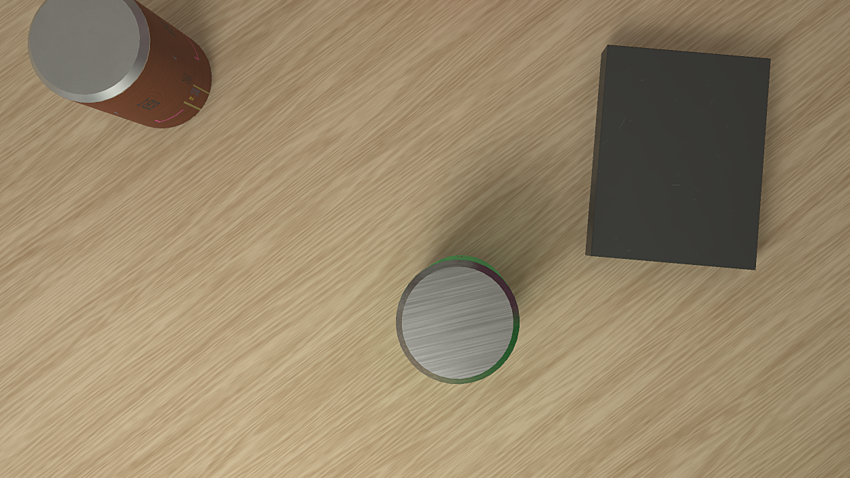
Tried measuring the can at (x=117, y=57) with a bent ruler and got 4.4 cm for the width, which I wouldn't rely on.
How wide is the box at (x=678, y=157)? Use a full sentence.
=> The width of the box at (x=678, y=157) is 12.1 cm.
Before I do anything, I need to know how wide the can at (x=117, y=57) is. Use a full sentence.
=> The physical width of the can at (x=117, y=57) comes out to 6.9 cm.
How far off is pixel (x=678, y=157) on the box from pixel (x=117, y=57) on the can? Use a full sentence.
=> Taking depth into account, pixel (x=117, y=57) on the can and pixel (x=678, y=157) on the box are 37.3 cm apart.
